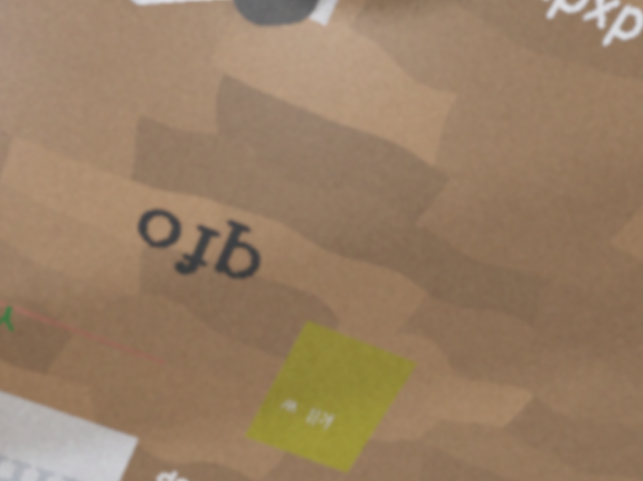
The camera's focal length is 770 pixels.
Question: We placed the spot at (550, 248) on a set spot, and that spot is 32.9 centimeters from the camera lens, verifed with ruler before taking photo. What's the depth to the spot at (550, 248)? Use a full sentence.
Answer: The depth at the spot at (550, 248) is 32.9 centimeters.

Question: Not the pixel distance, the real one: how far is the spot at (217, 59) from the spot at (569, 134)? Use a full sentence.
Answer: Between the spot at (217, 59) and the spot at (569, 134), the distance is 14.1 centimeters.

